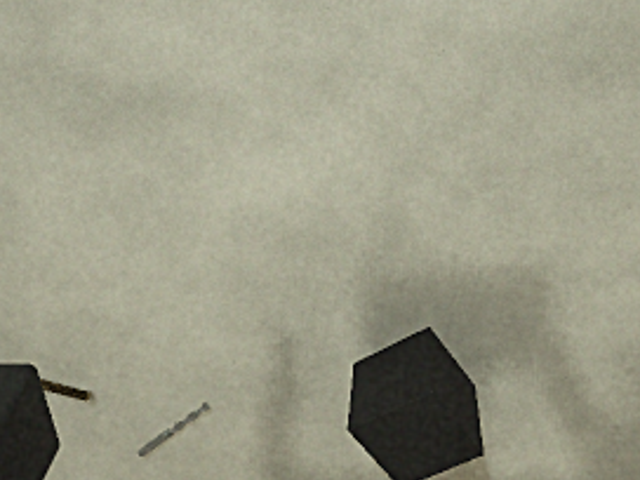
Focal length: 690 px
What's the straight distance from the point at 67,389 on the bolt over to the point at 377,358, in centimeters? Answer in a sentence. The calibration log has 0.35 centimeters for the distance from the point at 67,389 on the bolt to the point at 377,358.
I think there's been a mix-up: it looks like 15.2 centimeters, not 0.35 centimeters.
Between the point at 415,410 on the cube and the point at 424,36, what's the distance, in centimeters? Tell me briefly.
About 14.7 centimeters apart.
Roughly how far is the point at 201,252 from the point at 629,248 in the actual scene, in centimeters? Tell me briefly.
About 18 centimeters, straight-line.
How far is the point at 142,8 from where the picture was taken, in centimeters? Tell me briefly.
Maybe 24.9 centimeters.
